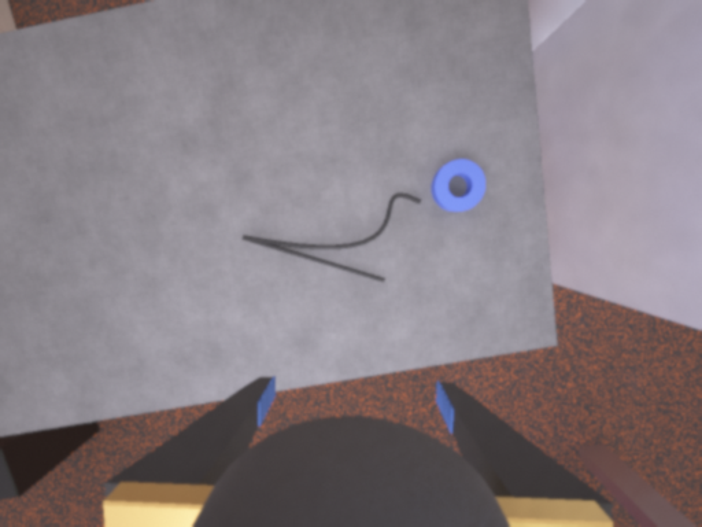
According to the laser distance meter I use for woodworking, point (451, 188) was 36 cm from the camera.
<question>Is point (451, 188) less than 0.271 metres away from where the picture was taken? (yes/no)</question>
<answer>No.</answer>
